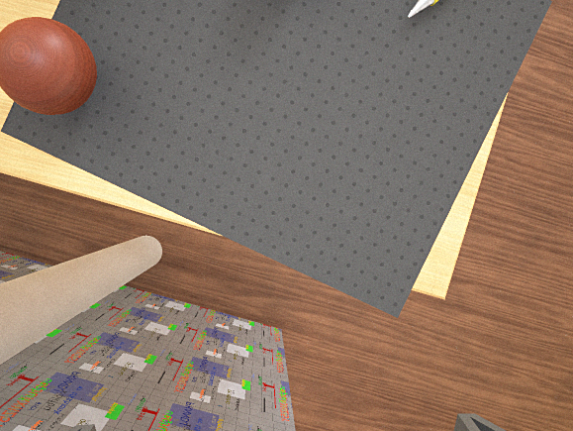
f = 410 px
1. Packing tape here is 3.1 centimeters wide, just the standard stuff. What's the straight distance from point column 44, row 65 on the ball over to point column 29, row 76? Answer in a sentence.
The straight-line distance between point column 44, row 65 on the ball and point column 29, row 76 is 1 centimeter.
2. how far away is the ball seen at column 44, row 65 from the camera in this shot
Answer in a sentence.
Measured from the camera, the ball seen at column 44, row 65 is 22.4 centimeters away.
